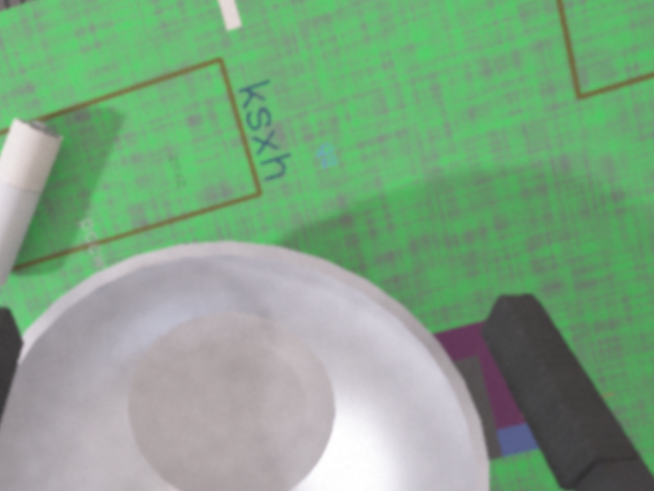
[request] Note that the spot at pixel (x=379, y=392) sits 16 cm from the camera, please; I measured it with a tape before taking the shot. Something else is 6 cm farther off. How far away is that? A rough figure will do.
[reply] 22 cm.
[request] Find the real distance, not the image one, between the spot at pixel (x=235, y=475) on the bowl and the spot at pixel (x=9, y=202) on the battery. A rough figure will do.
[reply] 11 cm.
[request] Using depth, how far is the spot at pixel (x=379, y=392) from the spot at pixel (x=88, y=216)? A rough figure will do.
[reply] 10 cm.
